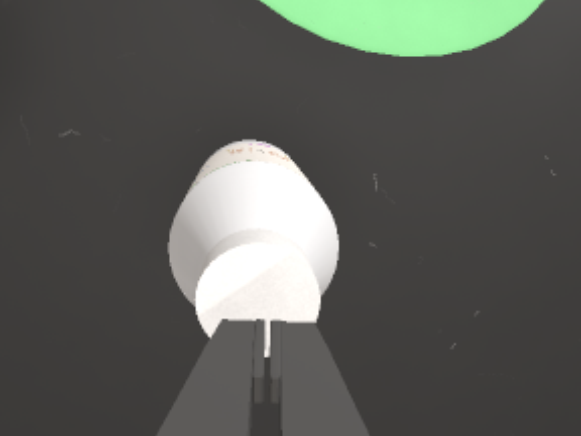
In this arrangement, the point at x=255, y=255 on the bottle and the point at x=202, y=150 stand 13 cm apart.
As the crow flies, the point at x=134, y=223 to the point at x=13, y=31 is 11.5 cm.
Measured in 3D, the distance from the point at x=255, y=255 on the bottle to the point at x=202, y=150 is 13 cm.
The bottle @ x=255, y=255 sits 11 cm from the camera.
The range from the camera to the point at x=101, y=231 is 23.4 cm.
